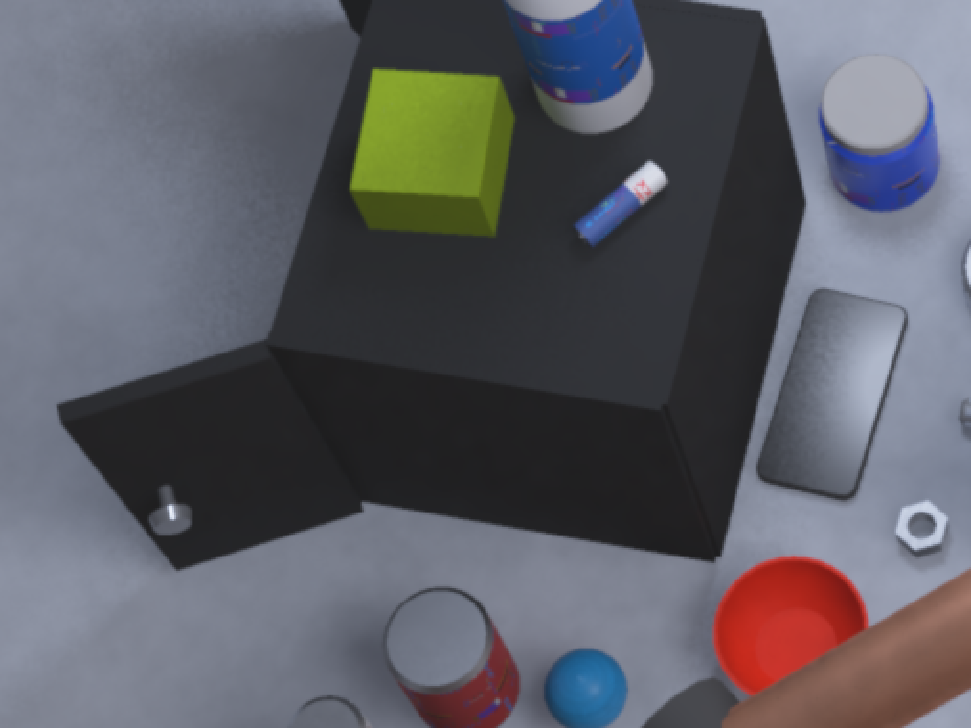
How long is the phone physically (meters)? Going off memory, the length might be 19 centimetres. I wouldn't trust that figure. 0.15 m
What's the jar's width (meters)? 0.08 m
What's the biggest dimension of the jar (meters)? 0.12 m
